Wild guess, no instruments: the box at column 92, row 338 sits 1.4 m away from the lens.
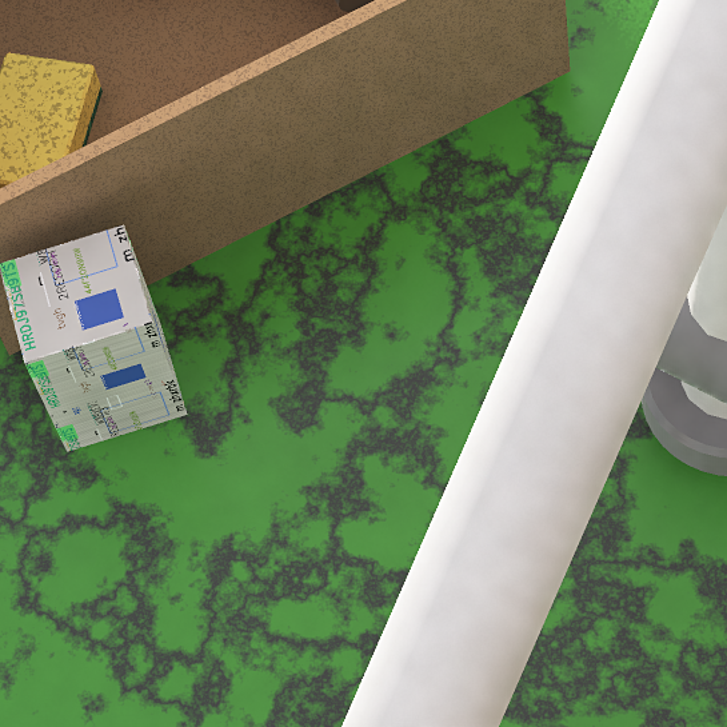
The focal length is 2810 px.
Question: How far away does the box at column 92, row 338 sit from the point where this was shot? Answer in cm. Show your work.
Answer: Real size ~ 8.0 cm
Opposite edges: (25, 360), (157, 318)
Size in the image = sqrt((157 - 25)**2 + (360 - 318)**2) = 139 px
Depth = focal length * real size / size in the image = 2810 * 8.0 / 139 = 161.7 cm
